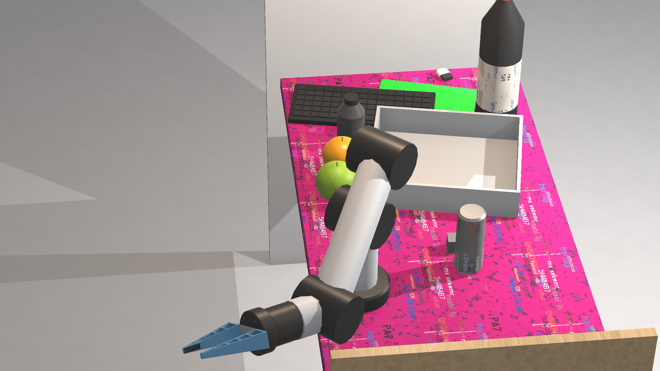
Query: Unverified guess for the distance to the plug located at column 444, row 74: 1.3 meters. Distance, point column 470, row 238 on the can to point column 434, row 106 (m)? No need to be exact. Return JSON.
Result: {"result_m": 0.5}
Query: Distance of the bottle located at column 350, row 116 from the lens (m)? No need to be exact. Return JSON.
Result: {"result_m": 3.6}
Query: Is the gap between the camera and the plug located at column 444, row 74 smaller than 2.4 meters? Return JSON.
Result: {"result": false}
